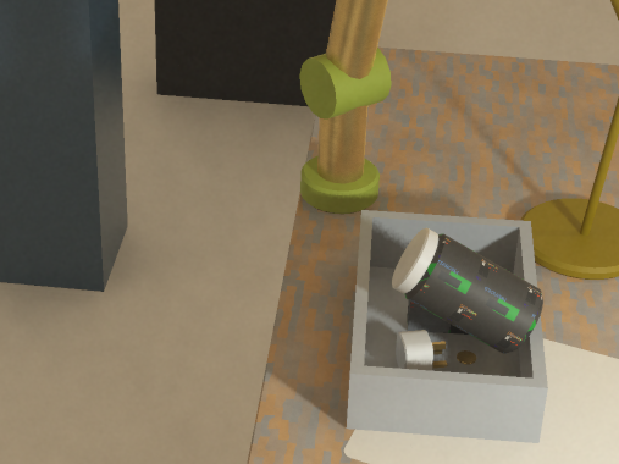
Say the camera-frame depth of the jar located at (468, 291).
1.52 metres.
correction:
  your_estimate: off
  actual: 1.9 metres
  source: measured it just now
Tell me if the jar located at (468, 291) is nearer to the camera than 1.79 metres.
No.
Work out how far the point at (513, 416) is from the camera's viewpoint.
1.89 metres.
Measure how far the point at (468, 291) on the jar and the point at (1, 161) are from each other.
2.12 metres.
